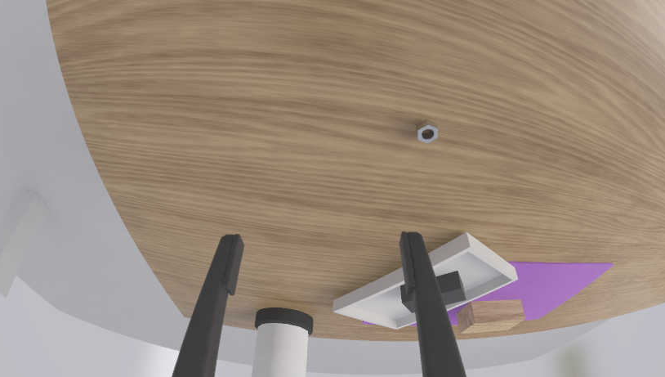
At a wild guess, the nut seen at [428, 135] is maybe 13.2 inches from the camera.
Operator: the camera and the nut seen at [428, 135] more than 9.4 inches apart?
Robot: no
